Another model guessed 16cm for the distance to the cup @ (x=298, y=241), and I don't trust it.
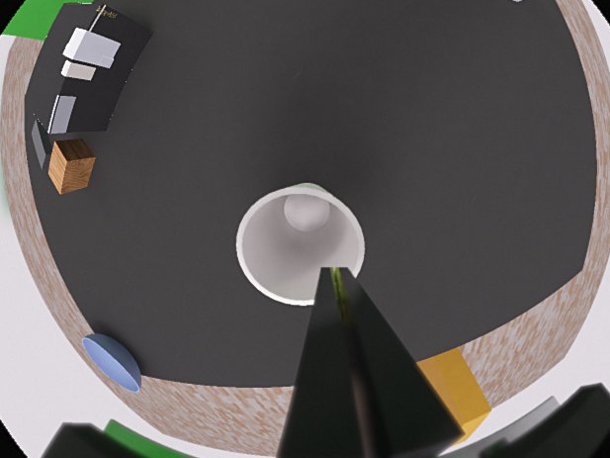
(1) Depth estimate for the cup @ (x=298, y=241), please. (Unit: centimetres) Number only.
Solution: 18.8
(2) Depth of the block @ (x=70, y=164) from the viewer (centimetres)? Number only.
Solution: 15.6
